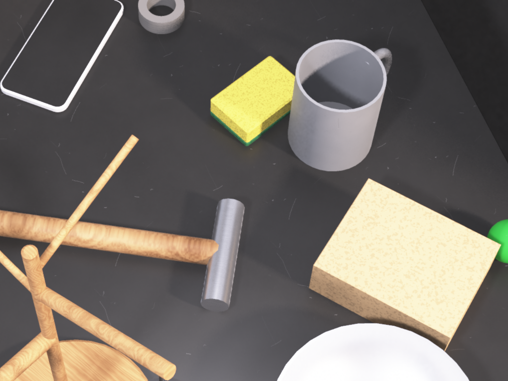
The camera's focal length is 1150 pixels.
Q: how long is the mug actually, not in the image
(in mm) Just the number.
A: 132
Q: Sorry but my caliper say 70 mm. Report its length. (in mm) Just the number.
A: 70
